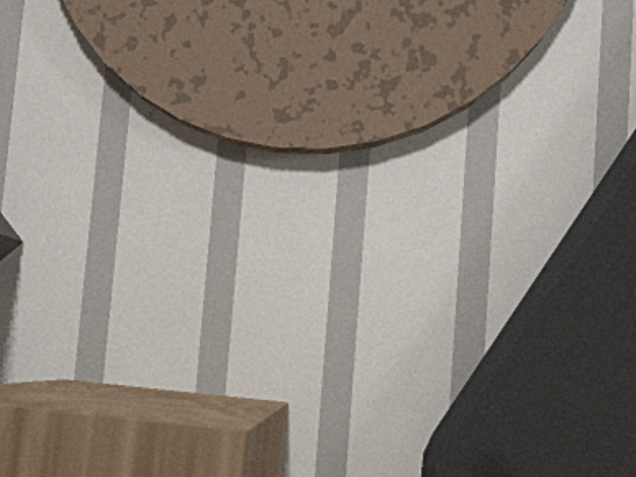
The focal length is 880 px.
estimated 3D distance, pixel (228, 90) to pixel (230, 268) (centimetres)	2.8
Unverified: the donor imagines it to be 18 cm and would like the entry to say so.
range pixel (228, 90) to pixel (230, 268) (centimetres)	2.8
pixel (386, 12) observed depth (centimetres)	14
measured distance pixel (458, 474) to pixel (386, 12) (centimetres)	7.1
